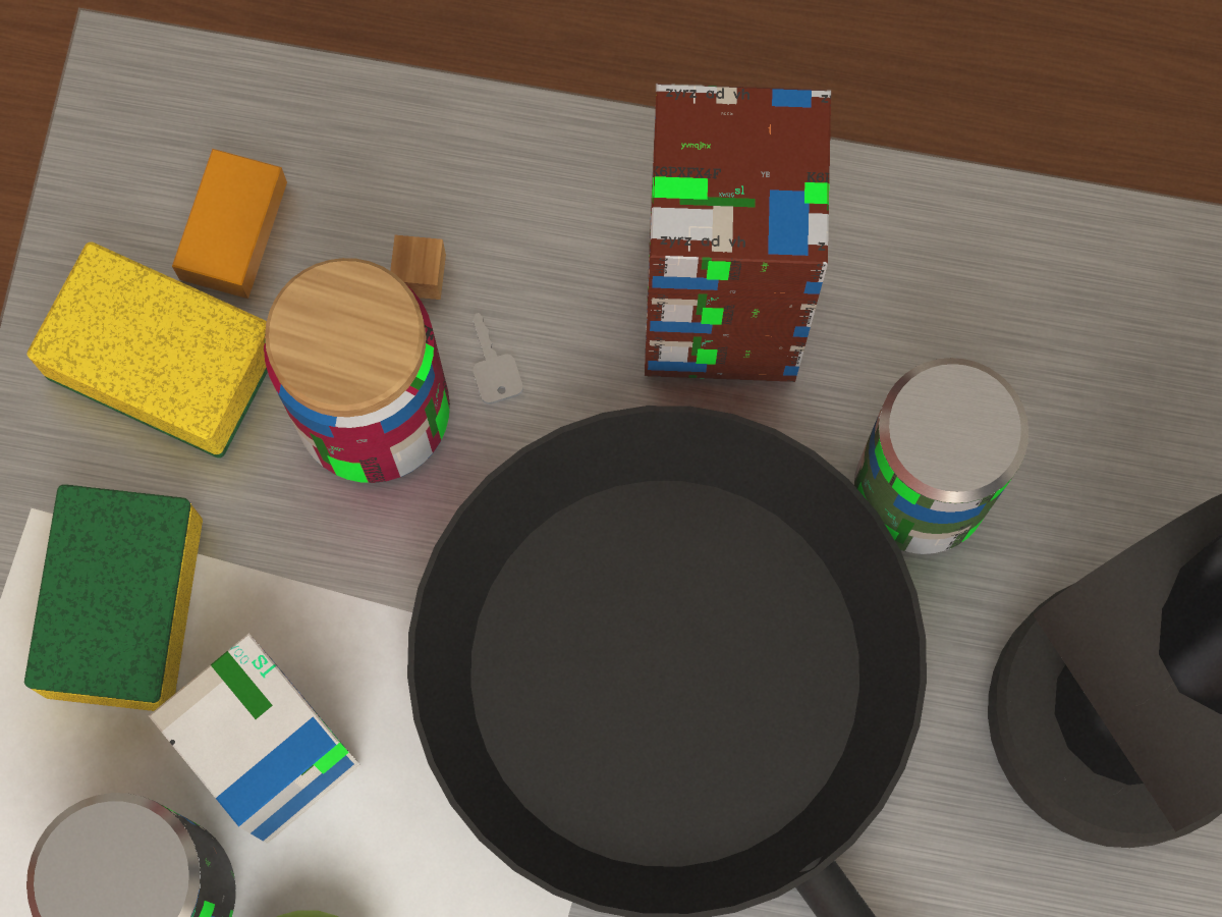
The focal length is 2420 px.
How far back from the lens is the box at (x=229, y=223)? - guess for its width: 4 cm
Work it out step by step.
Real size ≈ 4.0 cm
Edges: (191, 210), (267, 236)
Apparent size = sqrt((267 - 191)^2 + (236 - 210)^2) = 80 px
Distance = focal length * real size / apparent size = 2420 * 4.0 / 80 = 121.0 cm
